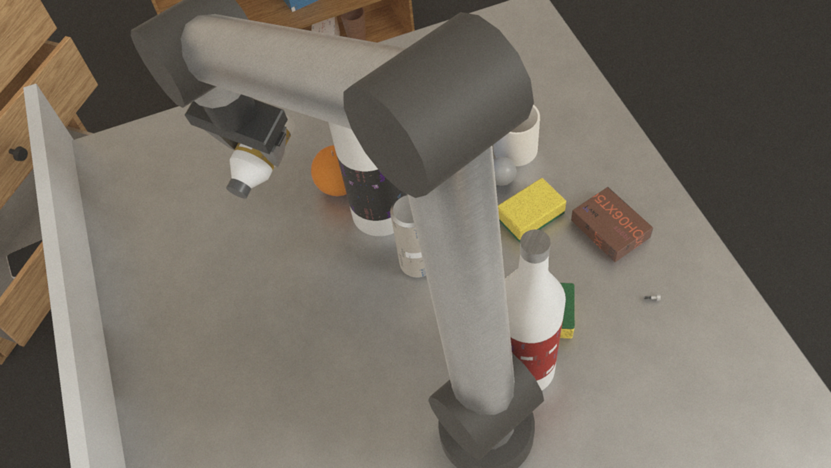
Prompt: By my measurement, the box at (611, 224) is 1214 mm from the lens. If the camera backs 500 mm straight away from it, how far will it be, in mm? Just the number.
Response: 1714

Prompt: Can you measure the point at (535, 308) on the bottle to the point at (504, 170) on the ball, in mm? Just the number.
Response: 392

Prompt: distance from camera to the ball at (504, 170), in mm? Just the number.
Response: 1270

